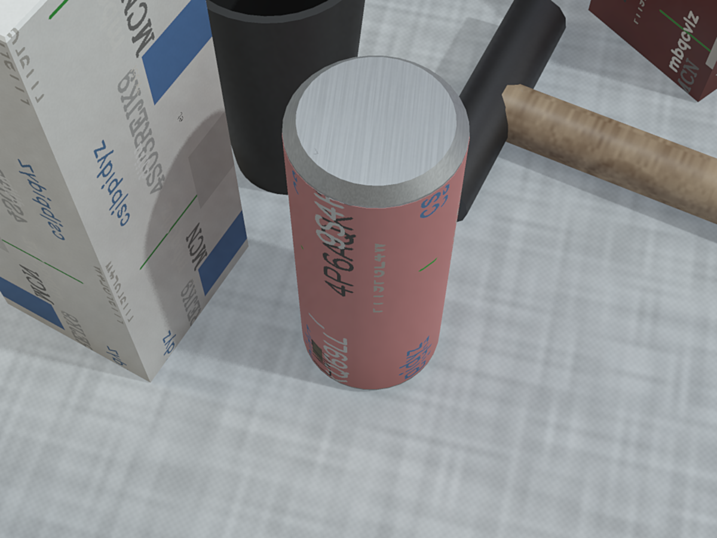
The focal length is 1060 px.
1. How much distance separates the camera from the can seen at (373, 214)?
0.29 m.
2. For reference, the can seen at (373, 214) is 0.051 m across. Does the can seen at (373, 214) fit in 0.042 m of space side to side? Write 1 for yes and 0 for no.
0
